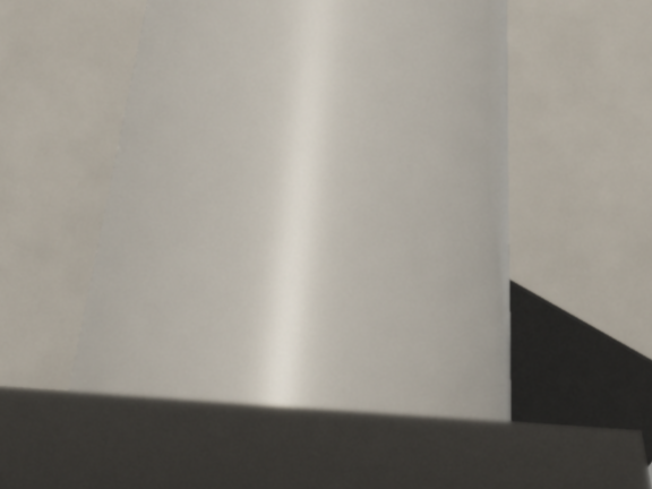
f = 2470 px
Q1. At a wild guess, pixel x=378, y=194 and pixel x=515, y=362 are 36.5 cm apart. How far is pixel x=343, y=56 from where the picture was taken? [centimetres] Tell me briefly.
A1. It's about 32 cm away.

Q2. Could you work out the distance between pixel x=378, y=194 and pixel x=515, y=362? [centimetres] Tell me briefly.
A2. About 47.1 cm apart.

